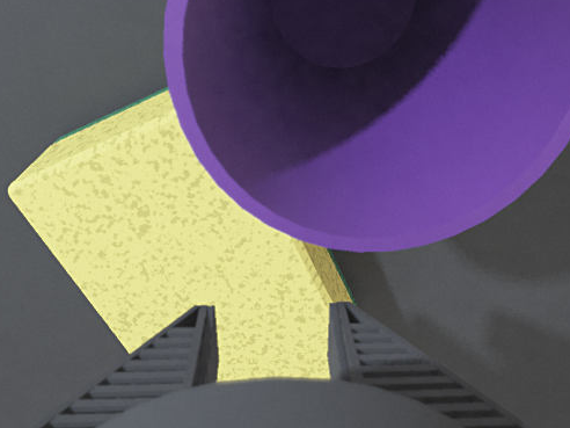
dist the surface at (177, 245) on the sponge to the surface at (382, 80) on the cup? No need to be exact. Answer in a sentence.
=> I get 0.08 m.
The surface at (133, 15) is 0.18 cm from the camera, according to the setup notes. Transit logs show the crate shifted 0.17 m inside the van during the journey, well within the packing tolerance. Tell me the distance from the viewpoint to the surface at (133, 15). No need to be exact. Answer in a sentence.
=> It looks closer to 0.18 m, so I'd double-check that 0.18 cm.
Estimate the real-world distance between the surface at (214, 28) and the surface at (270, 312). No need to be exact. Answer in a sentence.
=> The distance is about 0.1 m.
